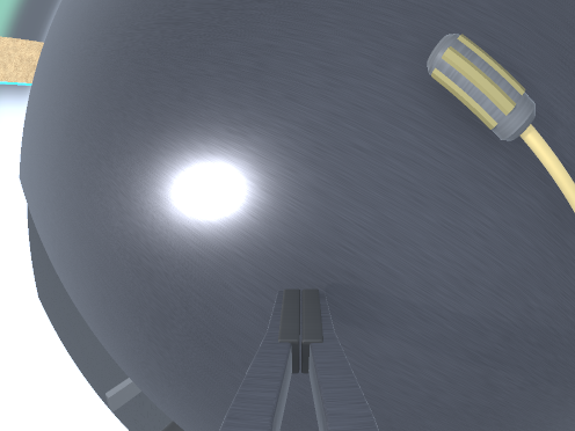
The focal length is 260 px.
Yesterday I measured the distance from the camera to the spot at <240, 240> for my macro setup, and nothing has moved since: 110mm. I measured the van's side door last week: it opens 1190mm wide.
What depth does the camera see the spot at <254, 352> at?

117mm.

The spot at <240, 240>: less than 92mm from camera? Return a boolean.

False

